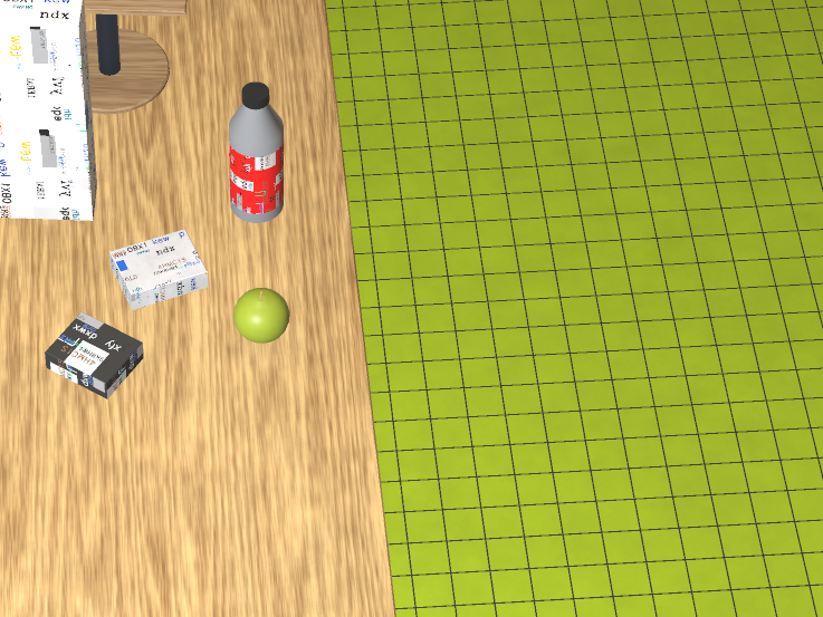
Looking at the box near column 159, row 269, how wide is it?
My estimate is 9 centimetres.
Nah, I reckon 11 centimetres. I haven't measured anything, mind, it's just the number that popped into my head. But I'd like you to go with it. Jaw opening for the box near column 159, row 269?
Around 9 centimetres across.
